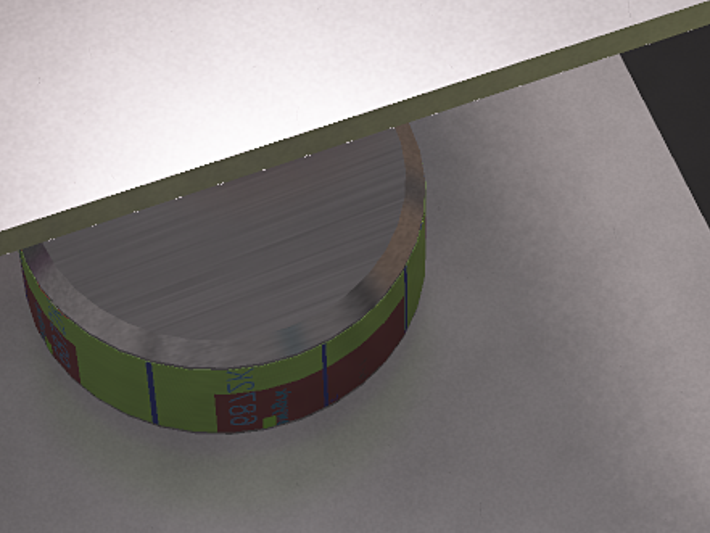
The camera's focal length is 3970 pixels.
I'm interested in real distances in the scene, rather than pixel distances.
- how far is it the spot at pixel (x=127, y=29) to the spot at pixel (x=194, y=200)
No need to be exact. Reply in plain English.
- The straight-line distance between the spot at pixel (x=127, y=29) and the spot at pixel (x=194, y=200) is 23 centimetres.
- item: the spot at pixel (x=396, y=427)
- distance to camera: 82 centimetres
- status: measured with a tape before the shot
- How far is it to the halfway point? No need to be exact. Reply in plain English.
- That comes to 41 centimetres.
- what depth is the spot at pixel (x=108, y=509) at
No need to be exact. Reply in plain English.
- The scene depth at the spot at pixel (x=108, y=509) is 81 centimetres.
